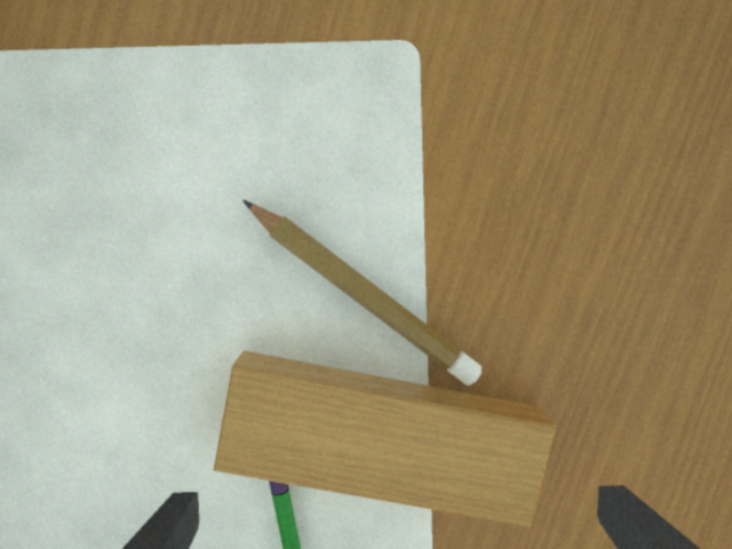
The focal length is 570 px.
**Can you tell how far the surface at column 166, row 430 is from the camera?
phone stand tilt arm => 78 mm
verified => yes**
256 mm.

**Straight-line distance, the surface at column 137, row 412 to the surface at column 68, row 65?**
148 mm.

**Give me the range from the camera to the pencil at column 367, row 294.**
240 mm.

